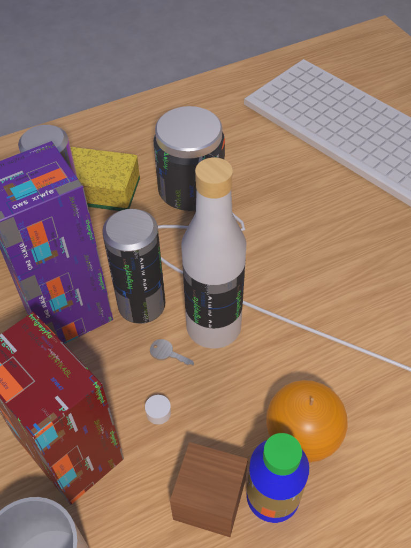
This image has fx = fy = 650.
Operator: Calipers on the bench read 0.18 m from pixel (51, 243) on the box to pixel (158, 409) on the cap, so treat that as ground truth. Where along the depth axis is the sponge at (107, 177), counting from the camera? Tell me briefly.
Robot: Along the camera's viewing axis, the sponge at (107, 177) is 0.739 m out.
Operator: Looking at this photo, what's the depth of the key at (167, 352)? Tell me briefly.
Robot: The range from the camera to the key at (167, 352) is 0.642 m.
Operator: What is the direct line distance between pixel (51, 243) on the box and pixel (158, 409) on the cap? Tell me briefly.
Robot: From pixel (51, 243) on the box to pixel (158, 409) on the cap it is 0.18 m.
